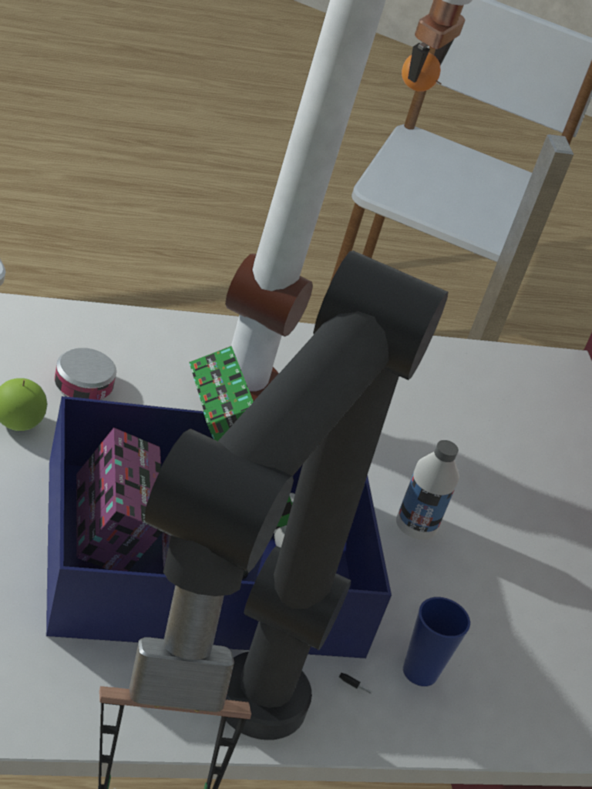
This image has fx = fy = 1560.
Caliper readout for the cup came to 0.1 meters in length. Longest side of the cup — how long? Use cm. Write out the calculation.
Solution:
Actual span ≈ 10.0 cm (as stated)
So the length is 10.0 cm.
